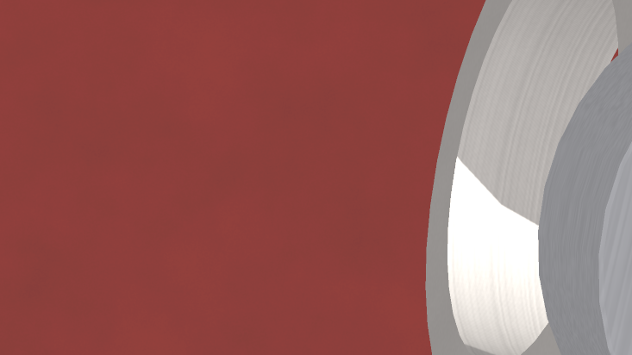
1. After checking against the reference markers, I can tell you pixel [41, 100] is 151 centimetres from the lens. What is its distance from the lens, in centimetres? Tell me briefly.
Pixel [41, 100] has a depth from the camera of 151 cm.
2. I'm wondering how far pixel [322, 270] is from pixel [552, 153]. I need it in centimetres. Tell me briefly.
Between pixel [552, 153] and pixel [322, 270], the distance is 85.1 cm.
